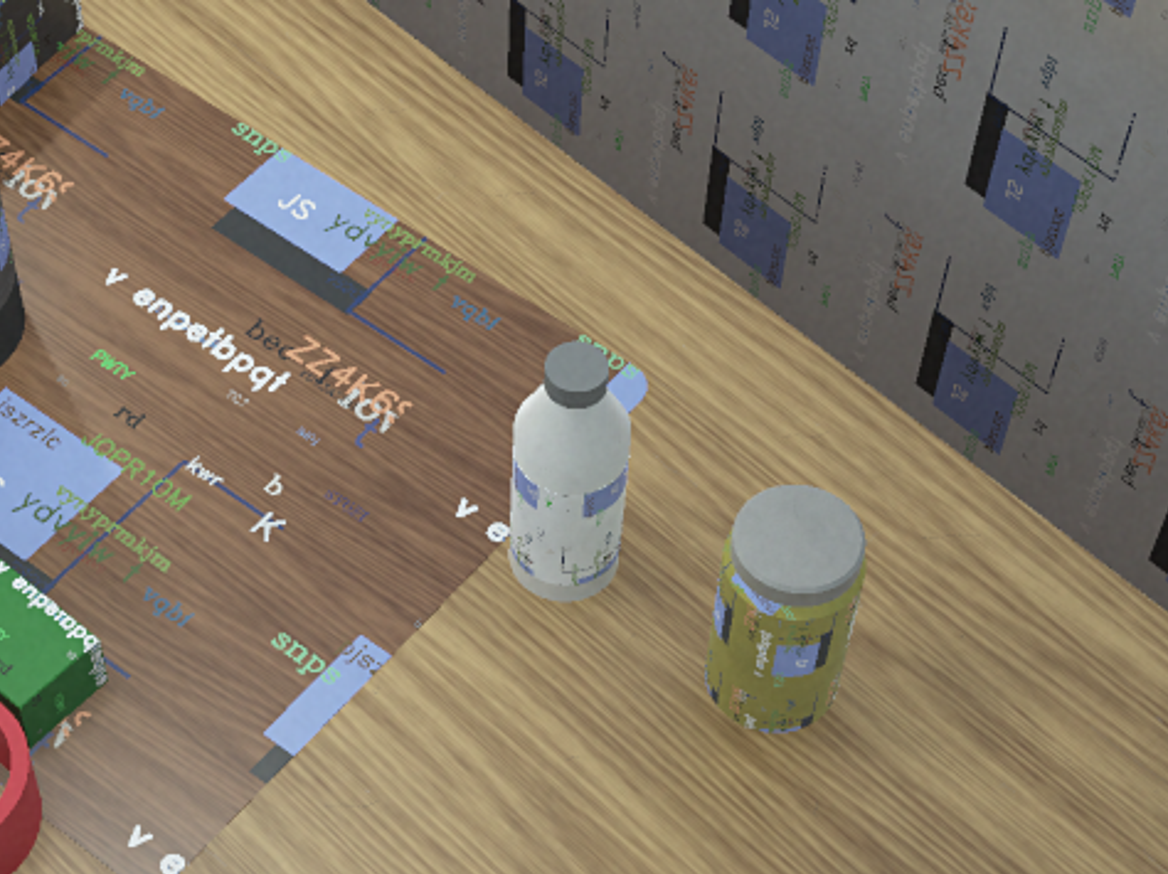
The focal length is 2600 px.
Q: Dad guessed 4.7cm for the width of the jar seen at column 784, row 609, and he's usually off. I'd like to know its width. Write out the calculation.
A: Depth ≈ 120.4 cm
Edge pixels: (718, 597), (854, 620)
Size in pixels = √((854 - 718)² + (620 - 597)²) = 138 px
True size = depth · size in pixels / focal length = 120.4 · 138 / 2600 = 6.4 cm
